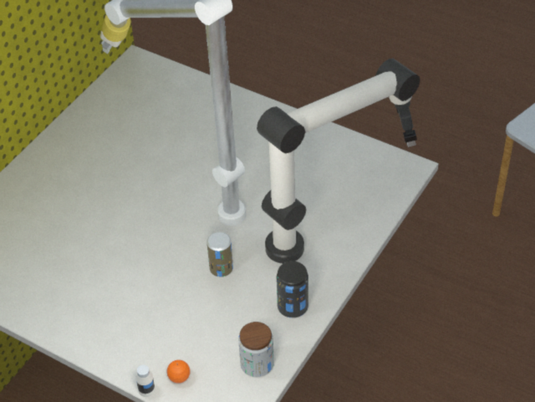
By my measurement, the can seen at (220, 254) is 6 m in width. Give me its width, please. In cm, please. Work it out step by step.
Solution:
6 m can't be right, so I'll go by the picture.
Depth ≈ 304.7 cm
Opposite edges: (208, 255), (232, 253)
Apparent span = √((232 − 208)² + (255 − 253)²) = 24 px
Focal length ≈ 1120 px
Actual span = depth × apparent span / focal length = 304.7 × 24 / 1120 = 6.5 cm
